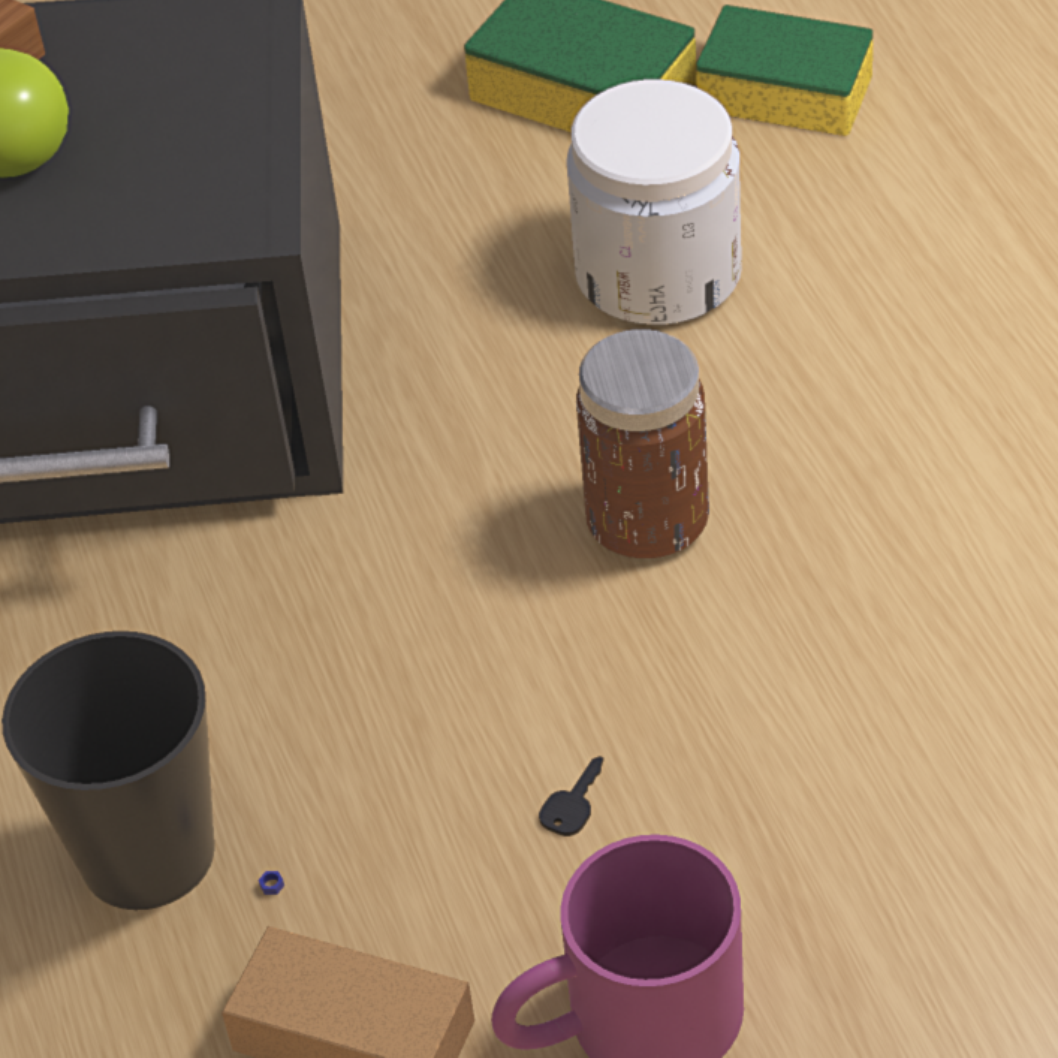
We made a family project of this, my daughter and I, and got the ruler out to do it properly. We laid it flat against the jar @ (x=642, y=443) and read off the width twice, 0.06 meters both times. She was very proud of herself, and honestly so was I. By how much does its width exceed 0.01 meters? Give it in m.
0.05 meters
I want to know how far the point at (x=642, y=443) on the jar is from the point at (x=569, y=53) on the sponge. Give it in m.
approx. 0.36 meters
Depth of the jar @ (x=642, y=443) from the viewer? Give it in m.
approx. 1.31 meters
